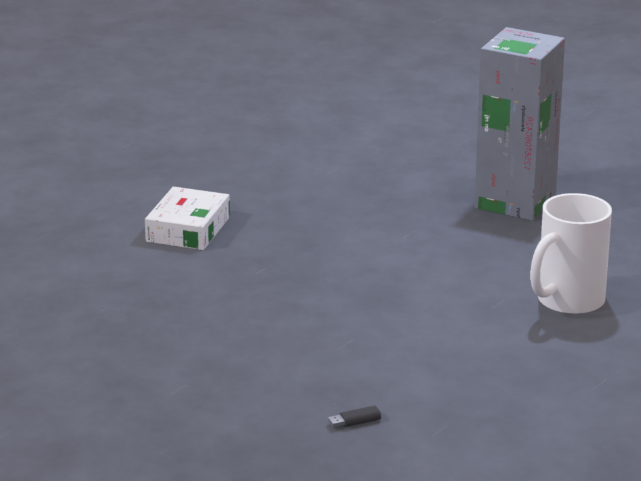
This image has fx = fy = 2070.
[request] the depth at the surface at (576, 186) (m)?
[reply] 2.37
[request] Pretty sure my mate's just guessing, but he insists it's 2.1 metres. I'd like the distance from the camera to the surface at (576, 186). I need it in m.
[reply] 2.37
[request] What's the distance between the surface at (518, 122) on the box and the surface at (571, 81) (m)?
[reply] 0.42
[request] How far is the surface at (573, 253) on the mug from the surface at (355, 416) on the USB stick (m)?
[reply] 0.31
